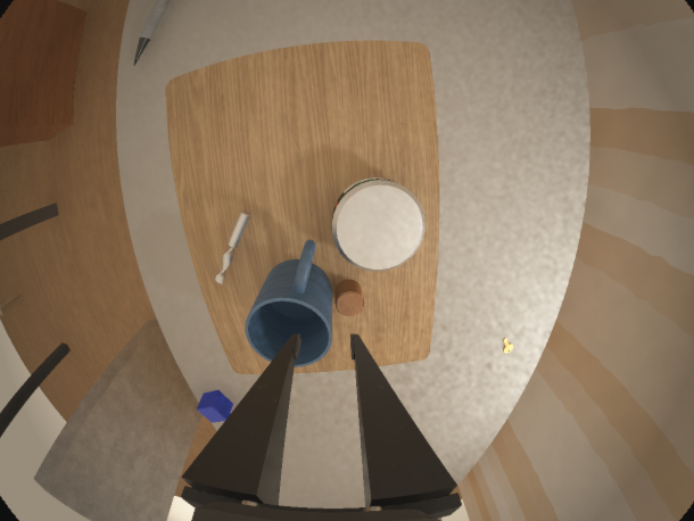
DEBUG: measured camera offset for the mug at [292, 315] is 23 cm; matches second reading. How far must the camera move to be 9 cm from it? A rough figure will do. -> 14 cm
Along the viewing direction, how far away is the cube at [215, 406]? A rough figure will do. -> Approx. 25 cm
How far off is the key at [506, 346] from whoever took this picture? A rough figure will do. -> Approx. 27 cm
